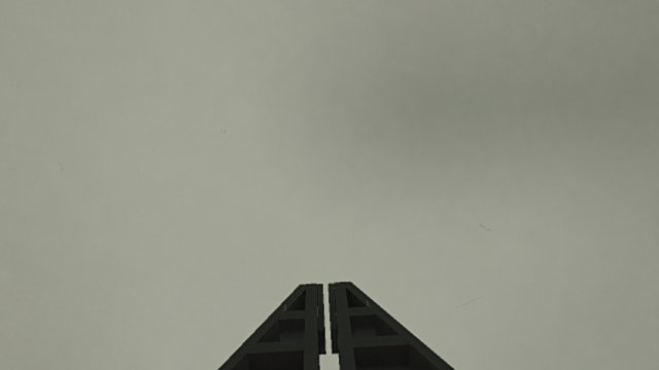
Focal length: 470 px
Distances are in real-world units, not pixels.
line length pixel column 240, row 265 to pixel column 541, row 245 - 135 mm
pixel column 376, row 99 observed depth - 180 mm
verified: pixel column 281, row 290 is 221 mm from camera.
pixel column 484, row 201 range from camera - 199 mm
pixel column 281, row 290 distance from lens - 221 mm
